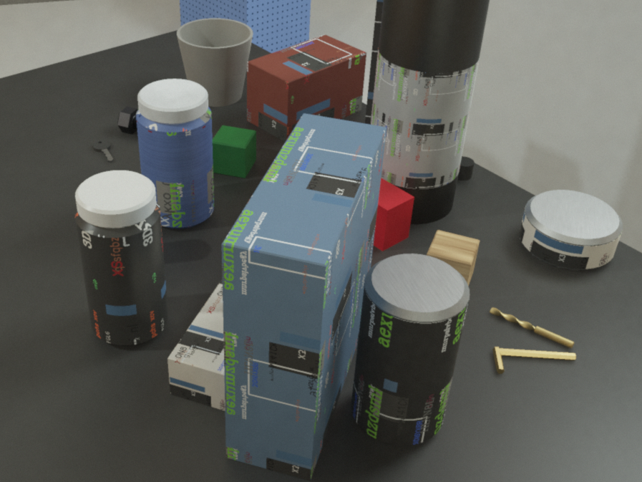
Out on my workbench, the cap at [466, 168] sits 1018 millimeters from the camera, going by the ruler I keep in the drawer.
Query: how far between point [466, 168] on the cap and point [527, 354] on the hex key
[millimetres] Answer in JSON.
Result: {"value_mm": 308}
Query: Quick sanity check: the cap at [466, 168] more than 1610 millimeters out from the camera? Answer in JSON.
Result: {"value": false}
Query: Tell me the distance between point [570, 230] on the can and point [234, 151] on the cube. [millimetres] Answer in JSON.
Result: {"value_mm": 392}
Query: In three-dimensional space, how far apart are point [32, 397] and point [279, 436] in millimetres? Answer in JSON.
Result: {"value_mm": 231}
